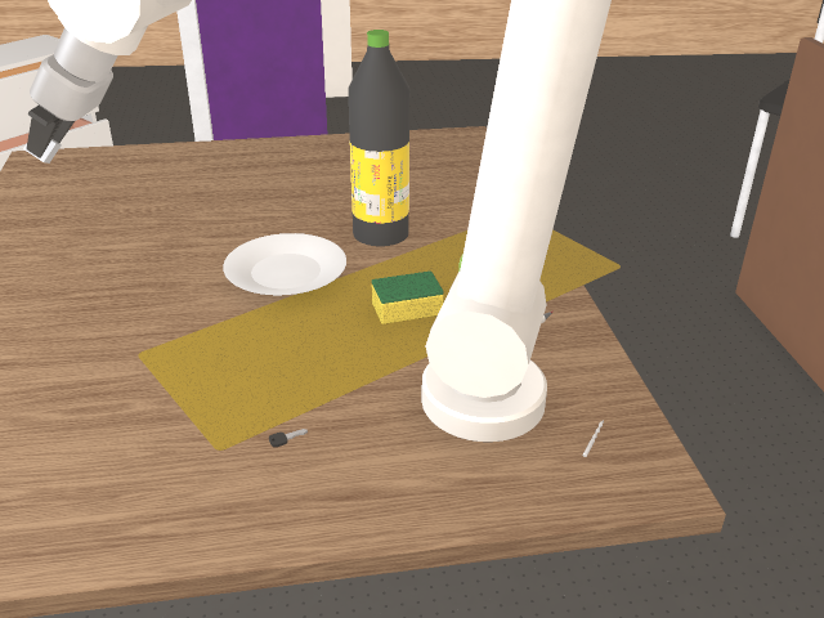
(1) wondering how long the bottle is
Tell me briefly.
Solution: The overall length of the bottle works out to 315mm.
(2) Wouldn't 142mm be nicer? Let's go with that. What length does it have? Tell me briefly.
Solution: The longest visible dimension of the bottle is 315mm.
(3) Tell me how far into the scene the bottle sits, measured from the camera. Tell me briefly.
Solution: The range from the camera to the bottle is 1214mm.
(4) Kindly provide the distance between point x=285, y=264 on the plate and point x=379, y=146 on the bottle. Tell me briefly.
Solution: The 3D distance between point x=285, y=264 on the plate and point x=379, y=146 on the bottle comes to 220mm.
